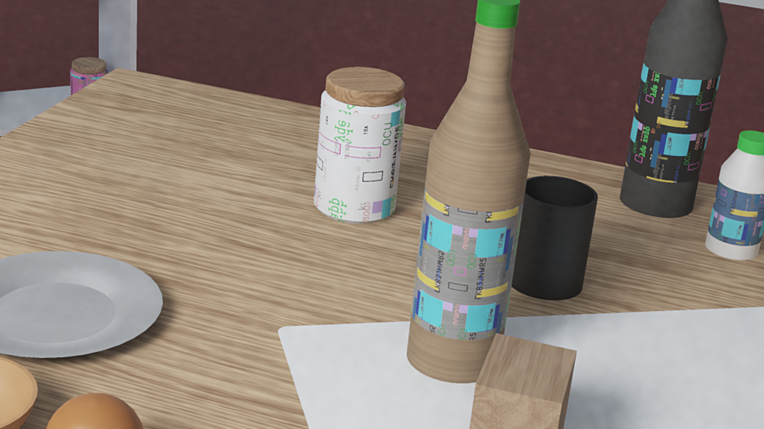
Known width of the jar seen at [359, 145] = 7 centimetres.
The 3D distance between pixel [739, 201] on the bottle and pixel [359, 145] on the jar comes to 31.9 centimetres.
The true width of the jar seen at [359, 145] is 7 centimetres.
